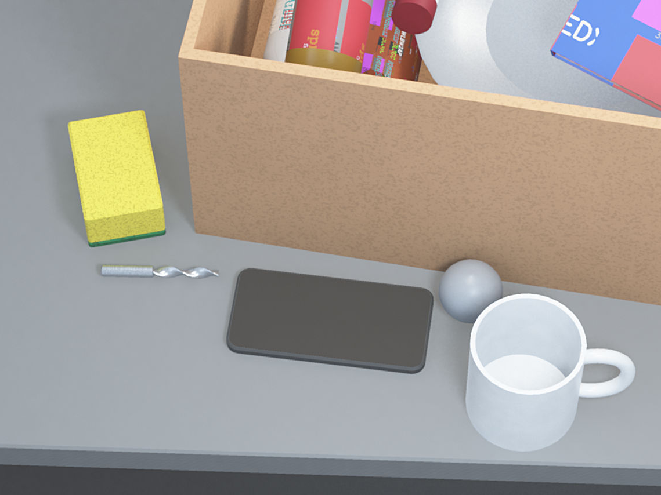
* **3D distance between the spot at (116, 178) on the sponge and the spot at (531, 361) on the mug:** 0.33 m.
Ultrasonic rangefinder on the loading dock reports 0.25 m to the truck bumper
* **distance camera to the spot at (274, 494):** 2.75 m.
